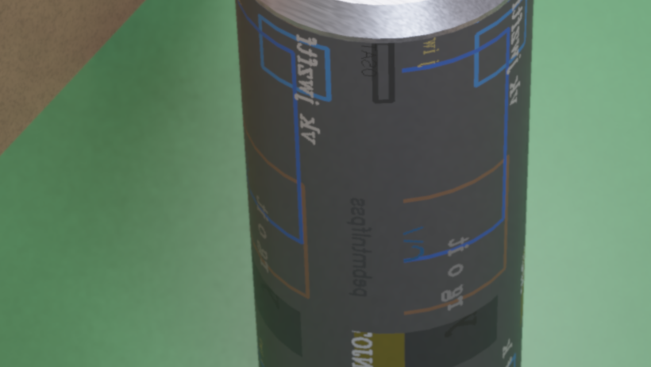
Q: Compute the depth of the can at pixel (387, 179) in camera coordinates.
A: 46.7 centimetres
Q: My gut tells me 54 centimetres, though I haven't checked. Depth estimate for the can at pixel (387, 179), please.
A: 46.7 centimetres
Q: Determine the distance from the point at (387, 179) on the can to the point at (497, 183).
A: 2.4 centimetres
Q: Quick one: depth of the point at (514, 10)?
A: 45.6 centimetres
